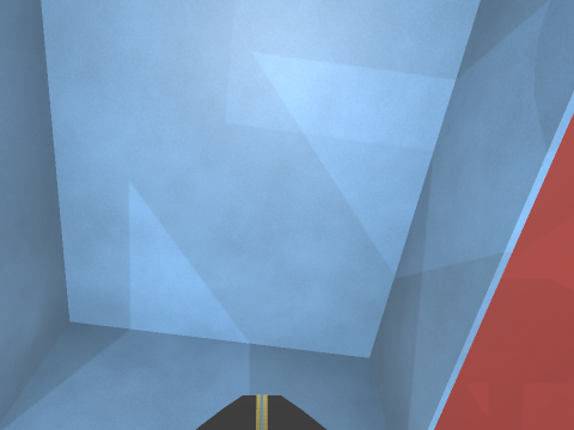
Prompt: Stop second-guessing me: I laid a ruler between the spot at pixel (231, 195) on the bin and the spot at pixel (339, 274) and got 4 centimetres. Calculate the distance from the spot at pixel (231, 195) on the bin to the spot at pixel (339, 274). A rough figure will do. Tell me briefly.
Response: 4 centimetres, going by the figure you gave.

